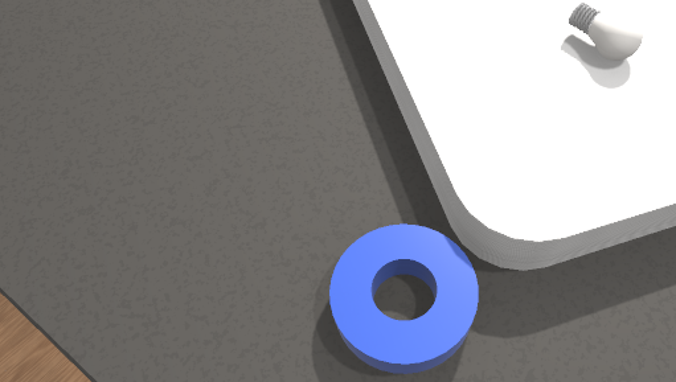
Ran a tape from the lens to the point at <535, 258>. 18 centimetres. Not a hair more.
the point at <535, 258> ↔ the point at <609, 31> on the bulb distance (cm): 13
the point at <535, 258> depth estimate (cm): 18
